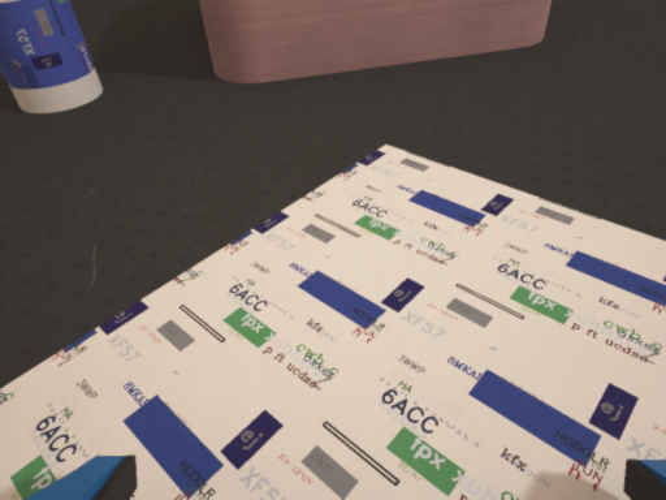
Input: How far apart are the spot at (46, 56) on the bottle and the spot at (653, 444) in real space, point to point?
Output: 32.8 cm.
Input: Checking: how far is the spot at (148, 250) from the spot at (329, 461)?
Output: 10.8 cm.
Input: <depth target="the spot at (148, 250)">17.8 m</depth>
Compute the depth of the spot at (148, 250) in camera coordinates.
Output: About 17.8 cm, going by the photo. Is 17.8 m a typo?
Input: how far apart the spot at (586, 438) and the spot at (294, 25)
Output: 26.8 cm.
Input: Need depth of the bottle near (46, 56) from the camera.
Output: 26.9 cm.
